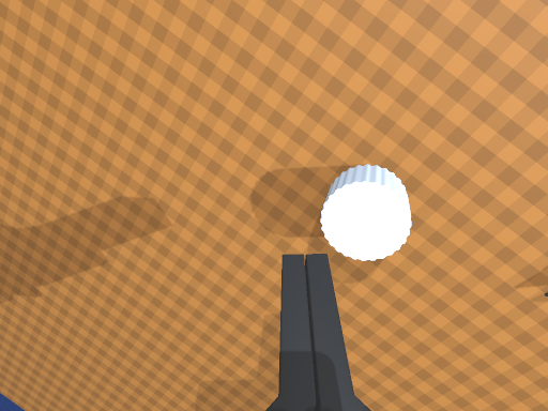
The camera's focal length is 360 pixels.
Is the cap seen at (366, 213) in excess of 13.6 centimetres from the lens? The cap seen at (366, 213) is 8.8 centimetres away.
No.

